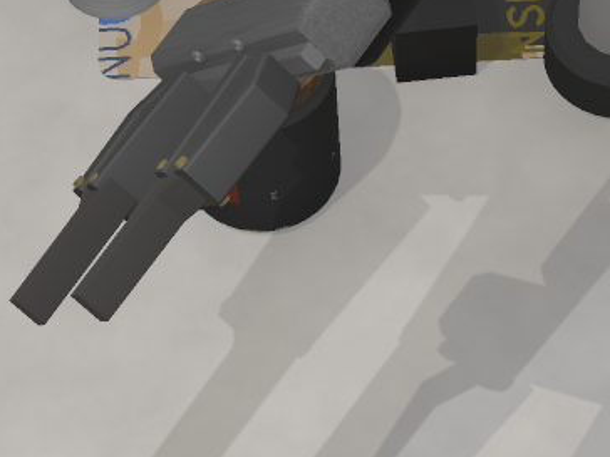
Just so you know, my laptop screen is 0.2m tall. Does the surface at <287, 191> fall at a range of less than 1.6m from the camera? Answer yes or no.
Yes
